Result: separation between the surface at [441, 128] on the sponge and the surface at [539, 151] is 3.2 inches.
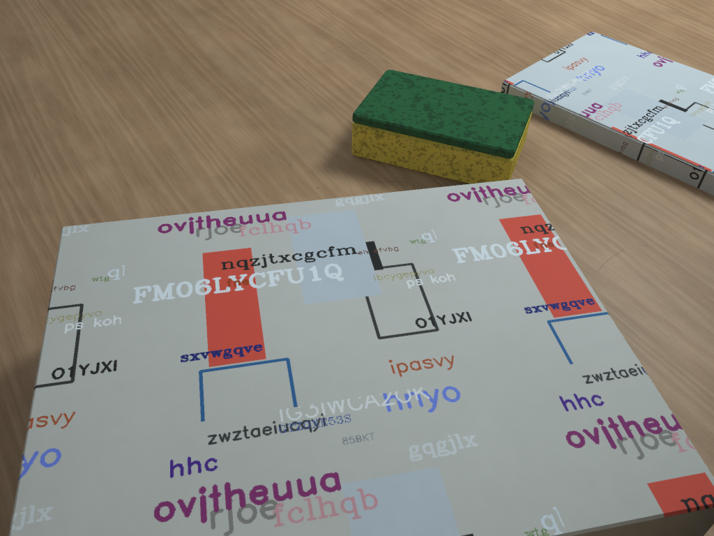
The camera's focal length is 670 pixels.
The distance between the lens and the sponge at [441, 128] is 15.9 inches.
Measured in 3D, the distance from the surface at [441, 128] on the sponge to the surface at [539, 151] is 3.2 inches.
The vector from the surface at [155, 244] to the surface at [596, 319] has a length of 7 inches.
